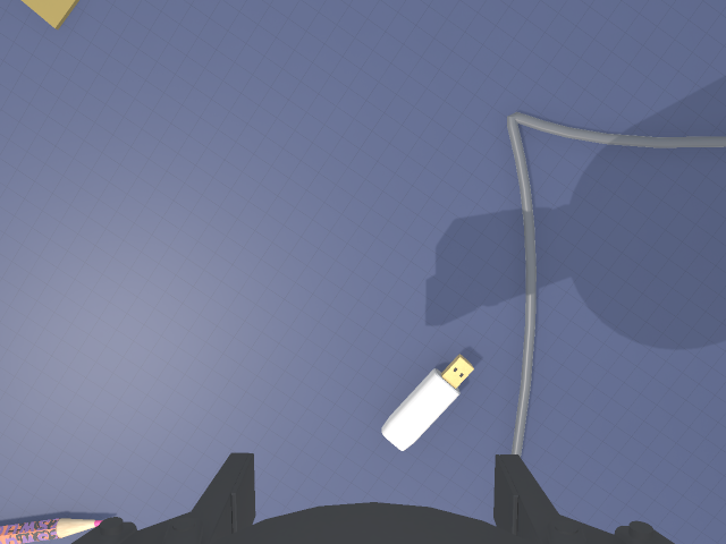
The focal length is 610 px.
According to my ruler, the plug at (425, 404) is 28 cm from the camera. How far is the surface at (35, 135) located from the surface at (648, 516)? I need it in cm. 33.9 cm.
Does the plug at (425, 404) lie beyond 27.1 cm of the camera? Yes.
